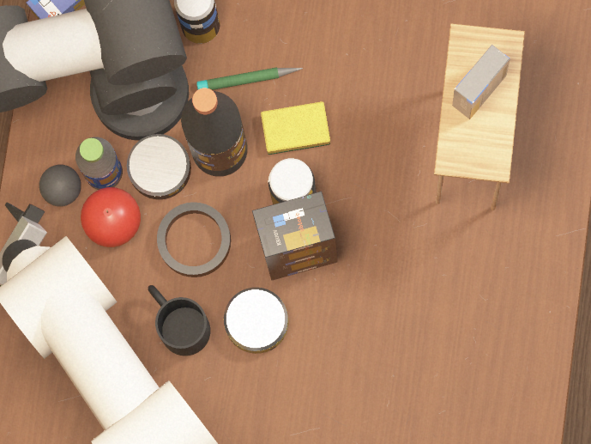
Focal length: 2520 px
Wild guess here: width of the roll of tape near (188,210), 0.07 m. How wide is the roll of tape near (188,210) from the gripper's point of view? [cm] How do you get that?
Depth ≈ 336.3 cm
Endpoints: (161, 256), (226, 223)
Size in pixels = √((226 - 161)² + (256 - 223)²) = 73 px
Actual size = depth × size in pixels / focal length = 336.3 × 73 / 2520 = 9.7 cm
